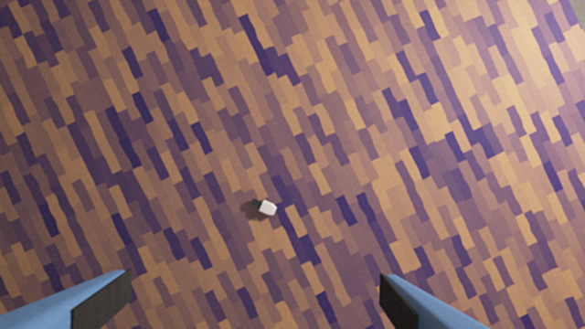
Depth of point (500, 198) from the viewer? Around 449 mm
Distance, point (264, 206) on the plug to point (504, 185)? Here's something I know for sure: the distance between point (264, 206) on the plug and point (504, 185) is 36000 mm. 36000 mm can't be right. It looks like about 304 mm.
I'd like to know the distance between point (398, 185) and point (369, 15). Around 217 mm
